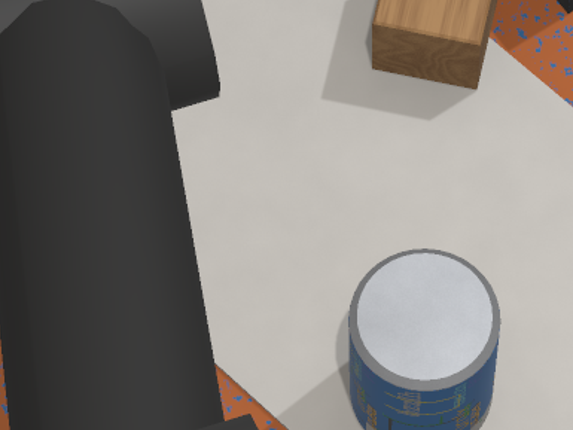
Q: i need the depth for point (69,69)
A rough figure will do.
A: about 46 inches
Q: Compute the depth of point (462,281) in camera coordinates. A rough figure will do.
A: about 60 inches
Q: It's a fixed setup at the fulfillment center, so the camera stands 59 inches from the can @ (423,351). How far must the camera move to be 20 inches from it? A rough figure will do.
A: 39 inches
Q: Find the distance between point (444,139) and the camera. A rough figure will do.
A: about 65 inches
